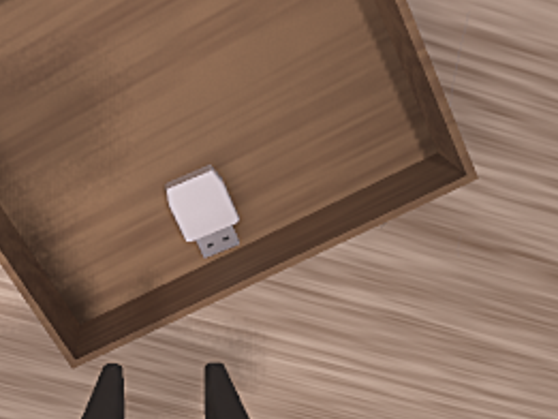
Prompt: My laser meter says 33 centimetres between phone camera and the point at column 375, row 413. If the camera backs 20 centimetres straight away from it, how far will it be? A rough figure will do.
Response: Going by the figure you gave, it's 53 centimetres.

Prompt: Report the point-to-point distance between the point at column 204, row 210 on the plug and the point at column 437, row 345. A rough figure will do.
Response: 12 centimetres

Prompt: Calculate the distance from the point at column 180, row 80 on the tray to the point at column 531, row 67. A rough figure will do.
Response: I get 12 centimetres.

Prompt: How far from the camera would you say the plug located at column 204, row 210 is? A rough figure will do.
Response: The depth is 27 centimetres.

